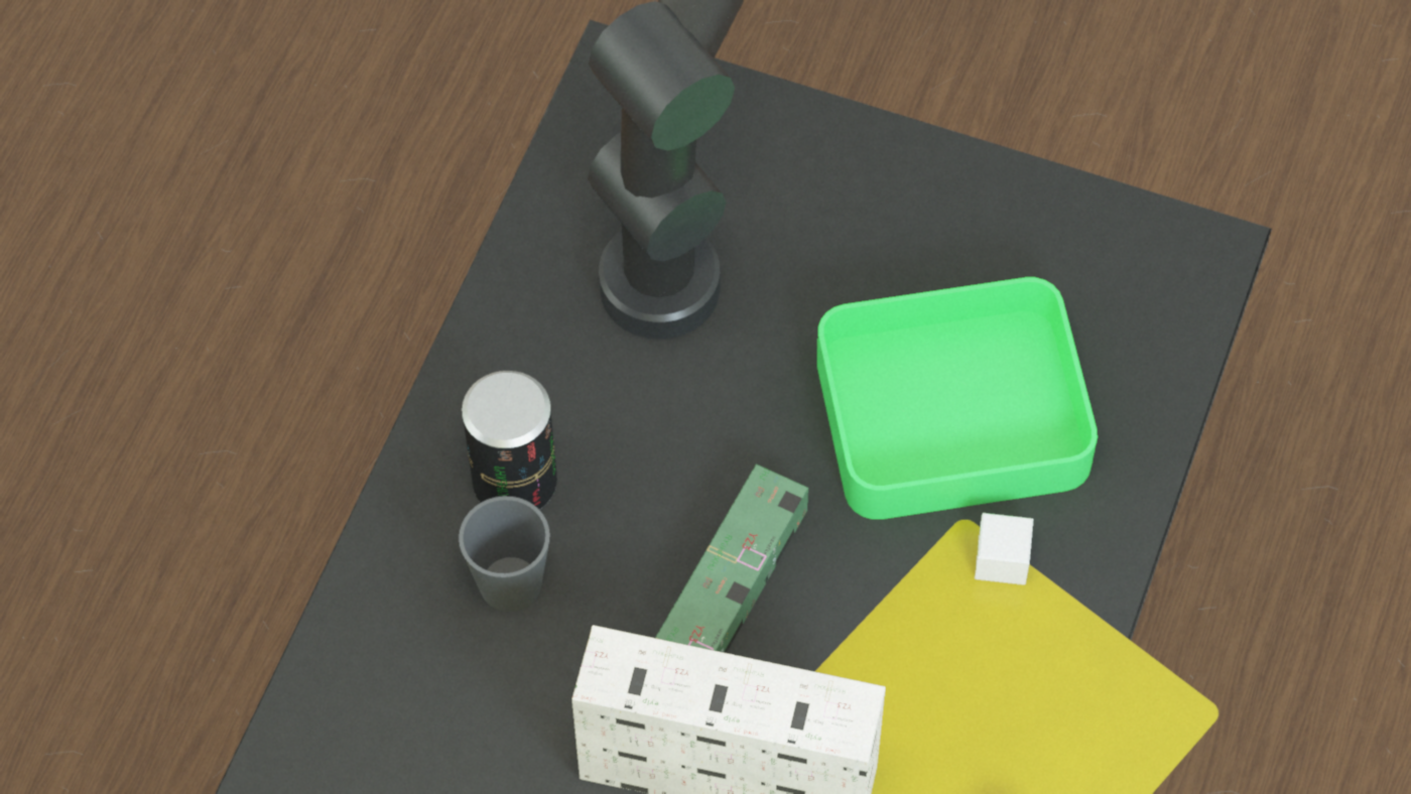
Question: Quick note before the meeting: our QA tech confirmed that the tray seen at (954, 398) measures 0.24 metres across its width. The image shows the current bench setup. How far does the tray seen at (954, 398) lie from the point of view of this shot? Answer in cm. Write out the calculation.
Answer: True size = 24.0 cm (your figure)
Edge pixels: (828, 417), (1082, 378)
Size in pixels = sqrt((1082 - 828)^2 + (417 - 378)^2) = 257 px
Focal length: about 3250 px
Distance from the camera = focal length * true size / size in pixels = 3250 * 24.0 / 257 = 303.5 cm
